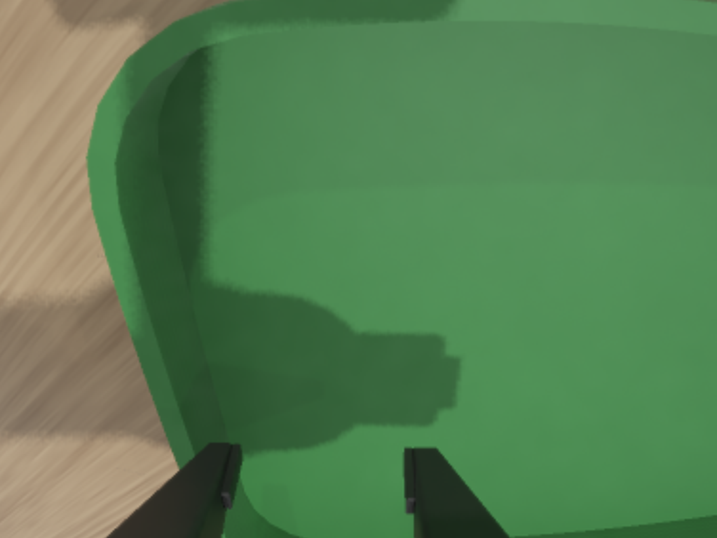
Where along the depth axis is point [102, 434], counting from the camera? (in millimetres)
~179 mm
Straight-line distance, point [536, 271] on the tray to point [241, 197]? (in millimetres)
~70 mm
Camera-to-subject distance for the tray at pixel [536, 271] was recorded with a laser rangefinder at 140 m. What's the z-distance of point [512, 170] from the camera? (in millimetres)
~130 mm
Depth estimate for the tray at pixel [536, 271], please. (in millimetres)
It looks closer to 142 mm, so I'd double-check that 140 m.
